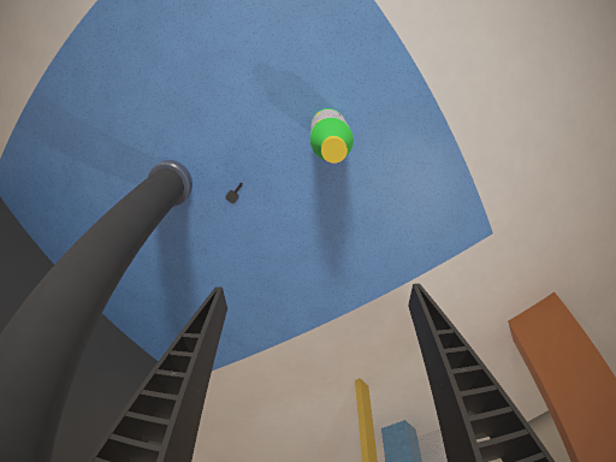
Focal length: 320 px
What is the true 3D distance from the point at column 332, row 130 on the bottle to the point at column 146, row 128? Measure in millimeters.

The 3D distance between the point at column 332, row 130 on the bottle and the point at column 146, row 128 comes to 365 mm.

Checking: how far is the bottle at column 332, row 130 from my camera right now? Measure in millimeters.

The distance between the lens and the bottle at column 332, row 130 is 377 mm.

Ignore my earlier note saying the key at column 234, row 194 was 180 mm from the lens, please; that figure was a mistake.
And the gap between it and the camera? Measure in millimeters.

In camera coordinates, the key at column 234, row 194 has a depth of 575 mm.

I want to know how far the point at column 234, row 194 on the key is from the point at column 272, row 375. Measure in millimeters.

The point at column 234, row 194 on the key and the point at column 272, row 375 are 2014 mm apart.

